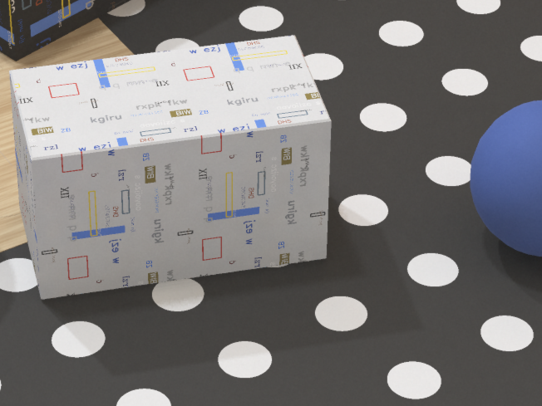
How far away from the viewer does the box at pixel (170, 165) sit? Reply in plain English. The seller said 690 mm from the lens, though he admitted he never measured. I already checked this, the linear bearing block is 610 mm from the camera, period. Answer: The distance between the lens and the box at pixel (170, 165) is 907 mm.
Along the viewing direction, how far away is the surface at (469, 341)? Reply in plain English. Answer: The scene depth at the surface at (469, 341) is 920 mm.
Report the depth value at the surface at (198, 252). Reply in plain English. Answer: The camera sees the surface at (198, 252) at a depth of 939 mm.
